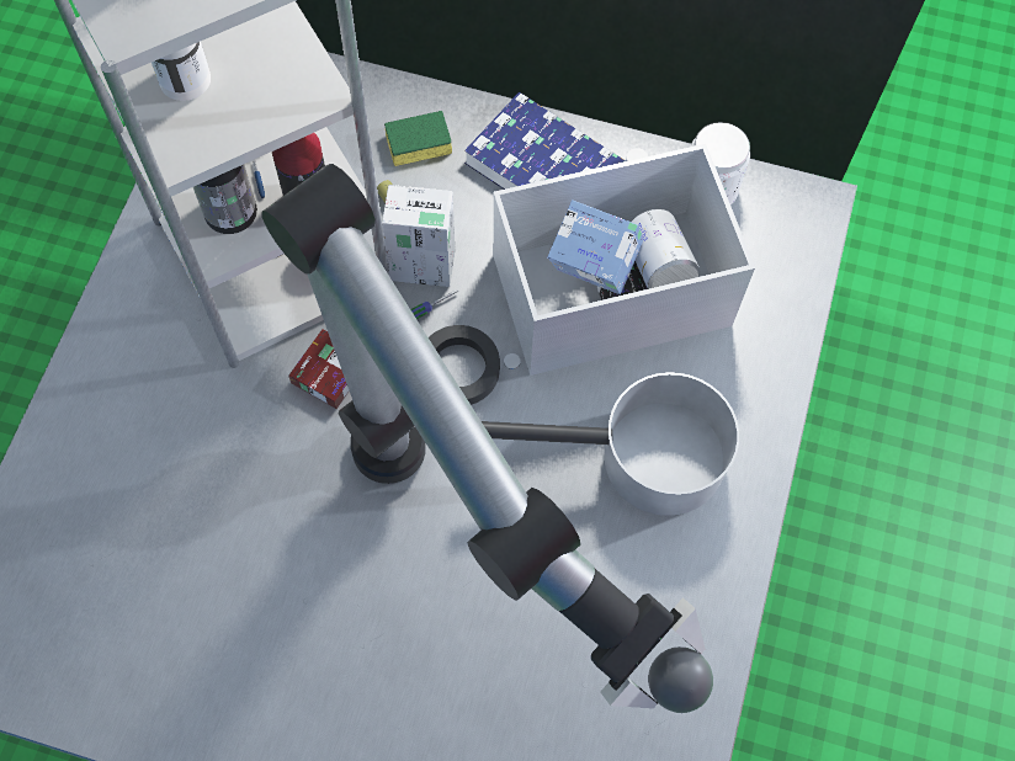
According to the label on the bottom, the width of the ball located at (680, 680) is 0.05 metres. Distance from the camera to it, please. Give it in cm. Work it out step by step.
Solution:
Actual size = 5.0 cm (given)
Opposite edges: (648, 679), (712, 679)
Size in pixels = 712 - 648 = 64 px
Focal length ≈ 1300 px
Distance = focal length · actual size / size in pixels = 1300 · 5.0 / 64 = 101.6 cm
